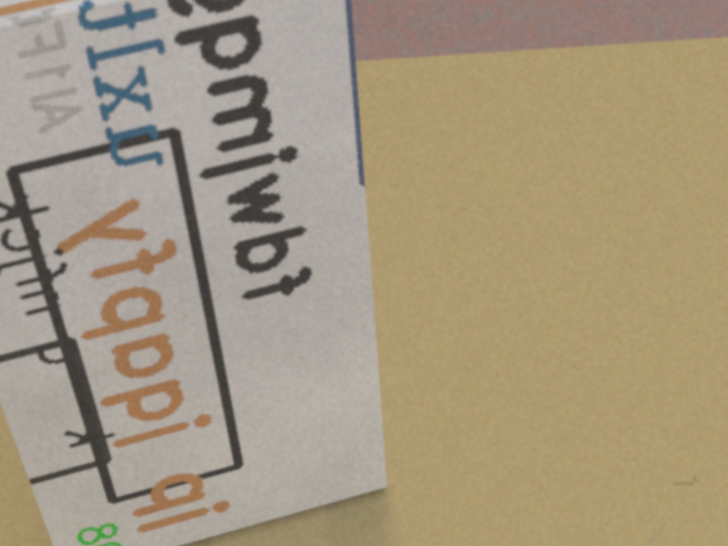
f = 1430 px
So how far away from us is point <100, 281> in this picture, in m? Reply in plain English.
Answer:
0.22 m, roughly.
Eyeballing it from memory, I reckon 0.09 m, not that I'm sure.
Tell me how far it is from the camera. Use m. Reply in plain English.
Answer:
Depth: 0.22 m.
